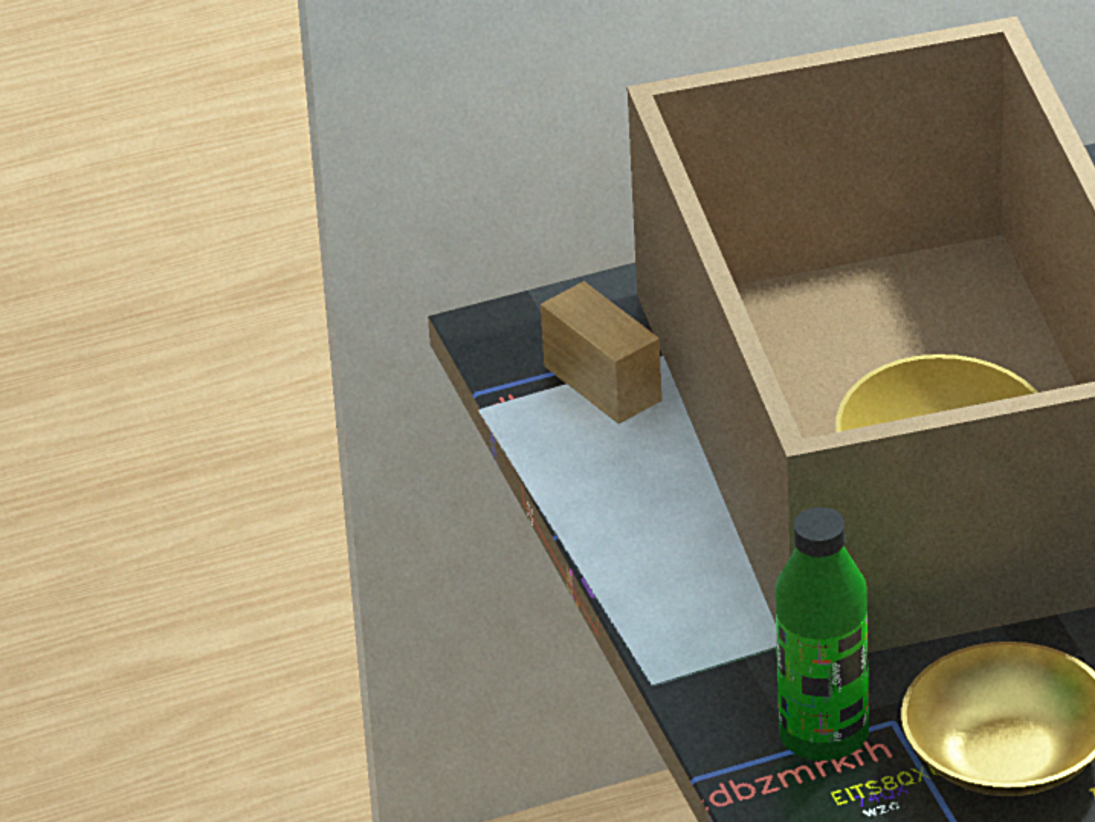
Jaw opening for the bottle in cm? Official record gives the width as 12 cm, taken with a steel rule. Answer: 12 cm.
